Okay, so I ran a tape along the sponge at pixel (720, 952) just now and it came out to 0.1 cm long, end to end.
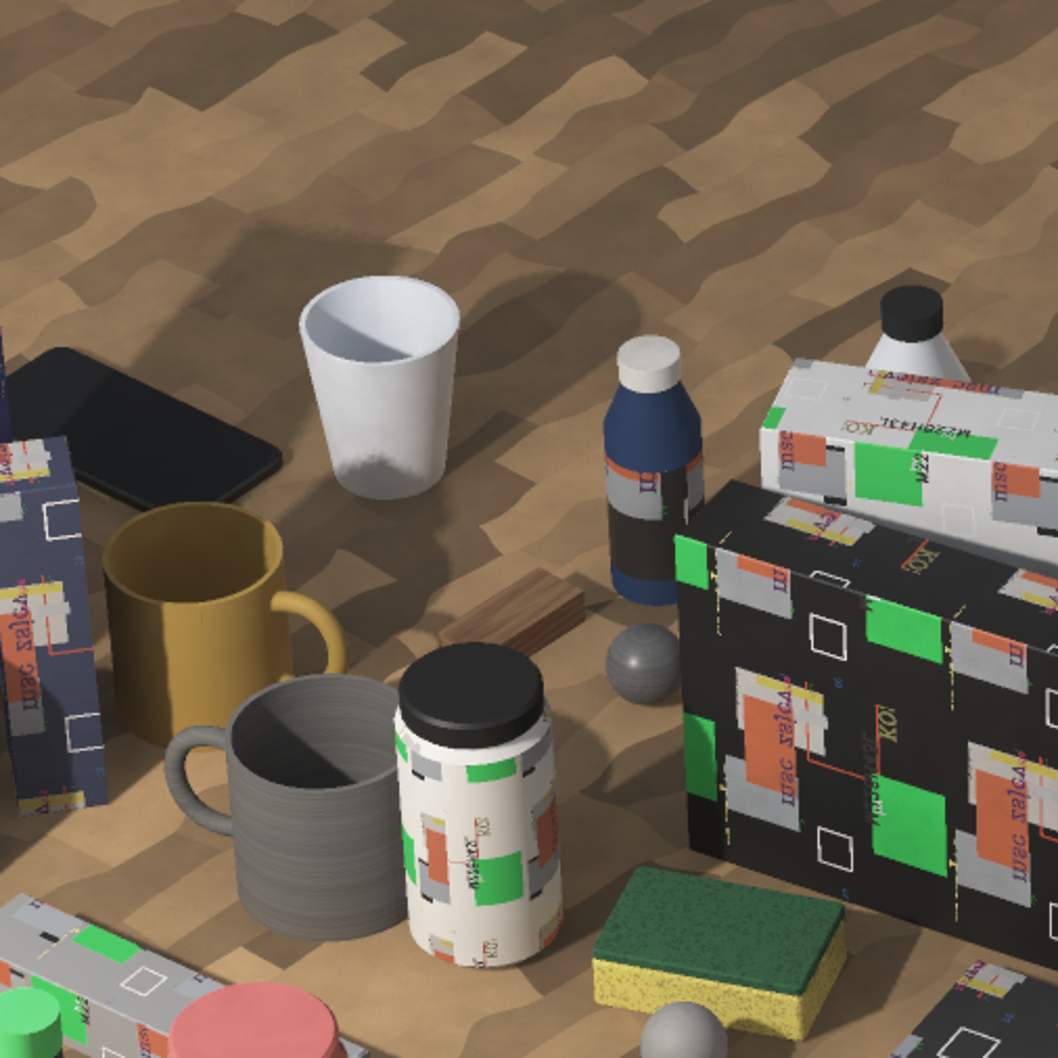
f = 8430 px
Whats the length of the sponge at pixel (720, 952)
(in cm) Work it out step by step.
0.1 cm can't be right, so I'll go by the picture.
Depth: about 386.4 cm
Endpoints: (604, 932), (836, 974)
Size in the image = sqrt((836 - 604)^2 + (974 - 932)^2) = 236 px
Real size = depth * size in the image / focal length = 386.4 * 236 / 8430 = 10.8 cm
